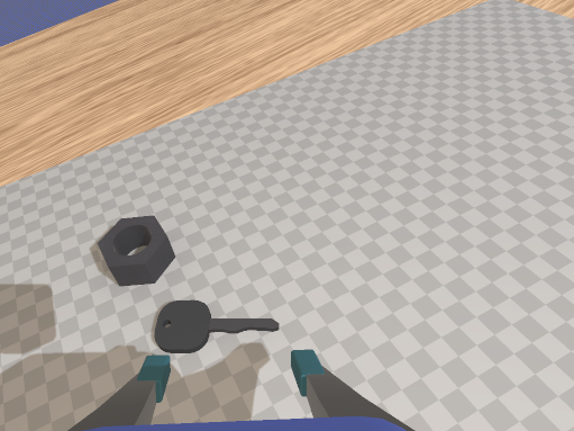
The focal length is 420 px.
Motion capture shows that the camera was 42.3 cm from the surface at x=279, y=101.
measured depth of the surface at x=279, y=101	42.3 cm.
